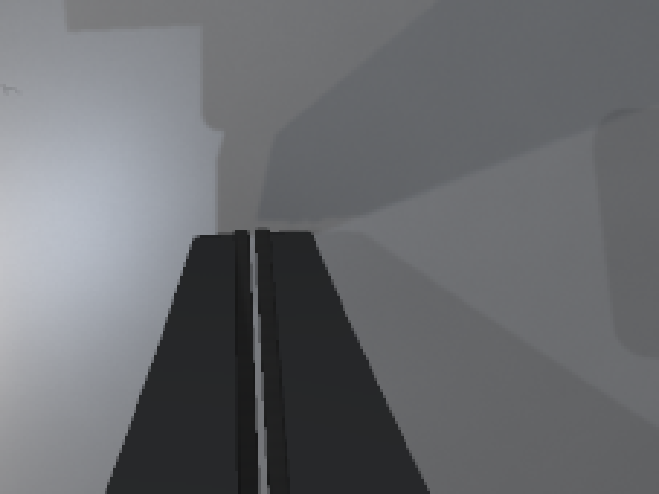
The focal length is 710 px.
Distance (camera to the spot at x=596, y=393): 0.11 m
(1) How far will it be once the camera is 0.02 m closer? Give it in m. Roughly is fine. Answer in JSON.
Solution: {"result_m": 0.09}
